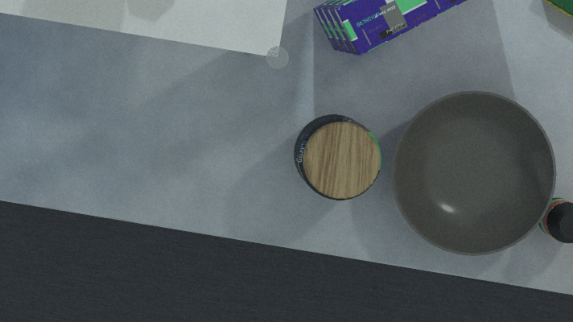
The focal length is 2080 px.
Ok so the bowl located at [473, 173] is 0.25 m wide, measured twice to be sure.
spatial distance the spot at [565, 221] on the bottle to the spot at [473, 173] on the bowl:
0.18 m
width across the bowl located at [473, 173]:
0.25 m
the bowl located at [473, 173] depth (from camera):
3.25 m
